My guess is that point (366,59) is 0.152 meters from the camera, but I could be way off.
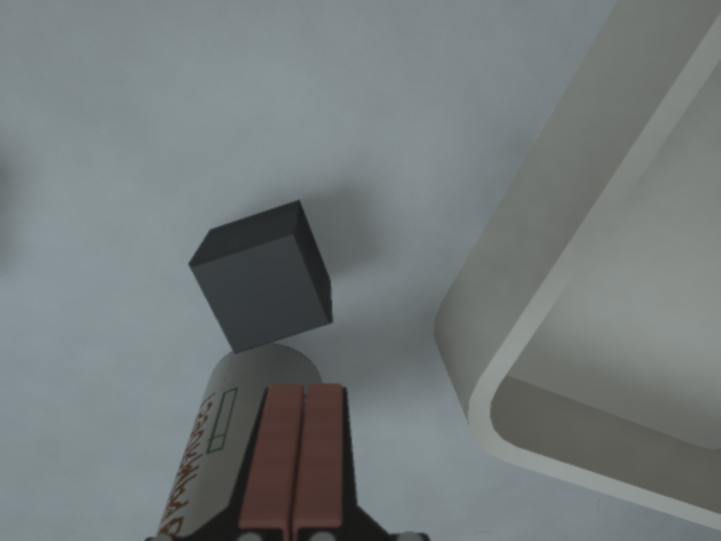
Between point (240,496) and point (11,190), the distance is 0.16 meters.
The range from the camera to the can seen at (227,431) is 0.165 meters.
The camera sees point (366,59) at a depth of 0.176 meters.
